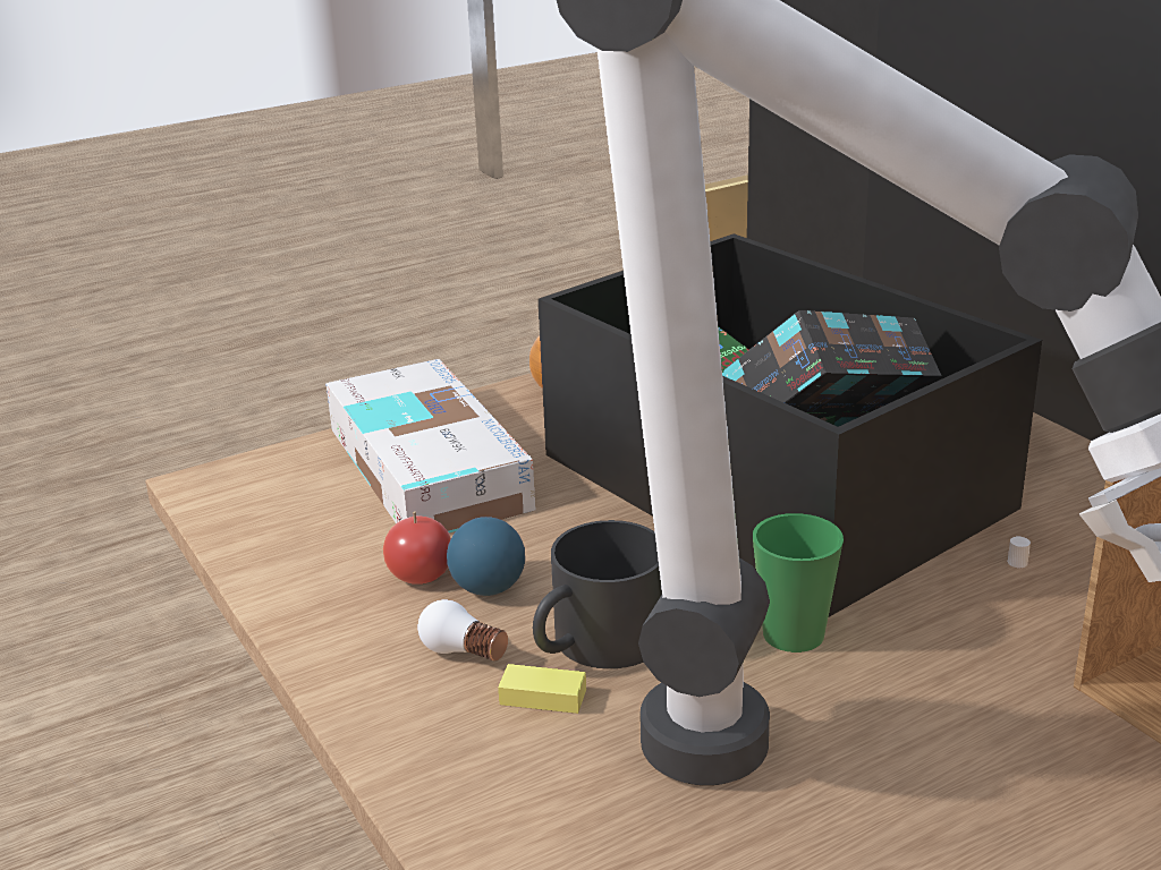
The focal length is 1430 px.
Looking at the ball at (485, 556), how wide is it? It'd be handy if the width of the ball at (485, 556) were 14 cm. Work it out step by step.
Distance ≈ 119.2 cm
Edge pixels: (458, 583), (513, 529)
Size in pixels = √((513 - 458)² + (583 - 529)²) = 77 px
Physical size = distance · size in pixels / focal length = 119.2 · 77 / 1430 = 6.4 cm
